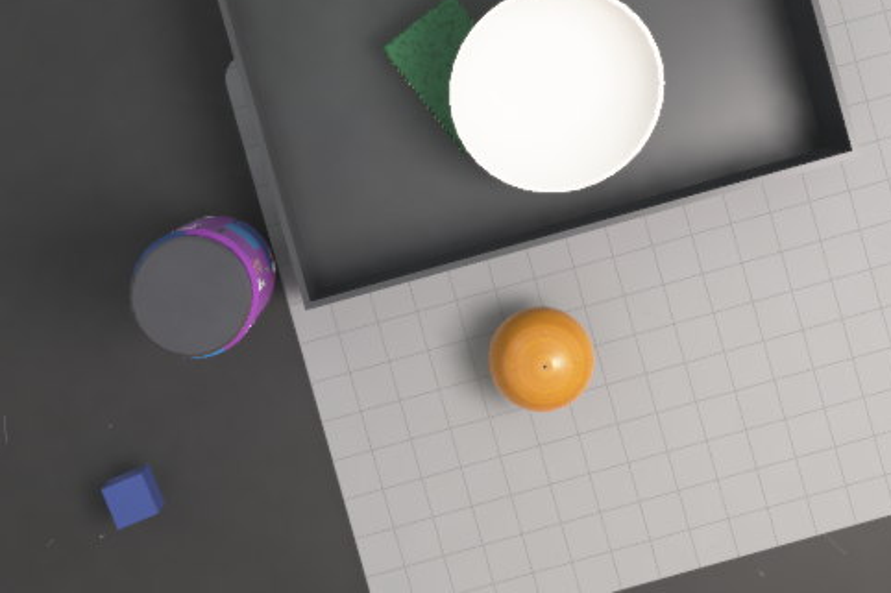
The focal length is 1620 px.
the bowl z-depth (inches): 43.5
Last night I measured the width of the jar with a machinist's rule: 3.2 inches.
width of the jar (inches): 3.2
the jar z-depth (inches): 40.6
